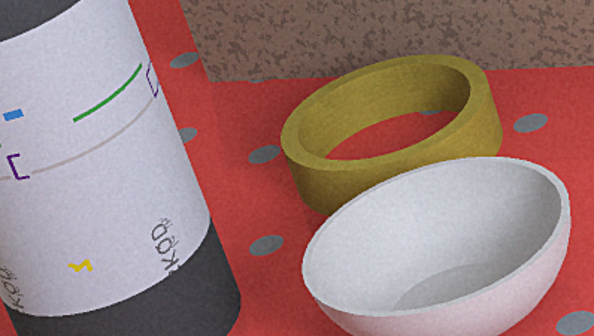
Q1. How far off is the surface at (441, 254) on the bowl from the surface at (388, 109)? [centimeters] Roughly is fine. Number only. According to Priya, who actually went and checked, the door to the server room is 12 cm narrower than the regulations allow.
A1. 14

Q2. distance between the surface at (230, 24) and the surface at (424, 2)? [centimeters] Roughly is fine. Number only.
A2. 10

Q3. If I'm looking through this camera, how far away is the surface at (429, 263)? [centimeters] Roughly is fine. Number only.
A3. 92

